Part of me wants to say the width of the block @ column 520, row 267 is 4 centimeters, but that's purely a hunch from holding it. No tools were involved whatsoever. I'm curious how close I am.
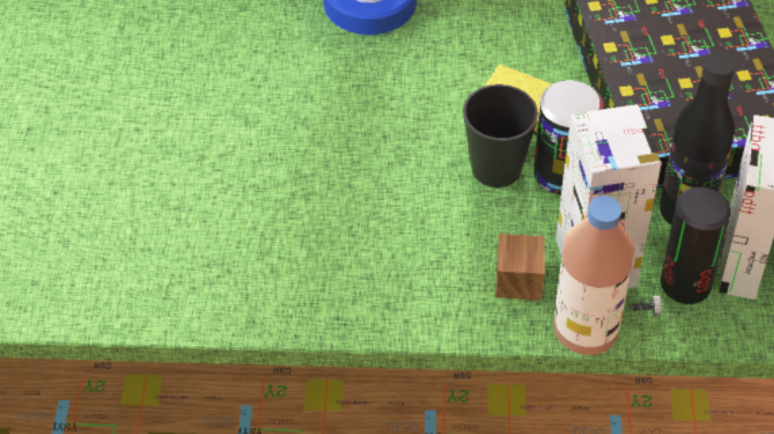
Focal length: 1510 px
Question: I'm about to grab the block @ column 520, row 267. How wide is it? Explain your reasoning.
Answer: Distance ≈ 152.8 cm
Endpoints: (496, 266), (542, 268)
Size in the image = sqrt((542 - 496)^2 + (268 - 266)^2) = 46 px
Real size = distance * size in the image / focal length = 152.8 * 46 / 1510 = 4.7 cm
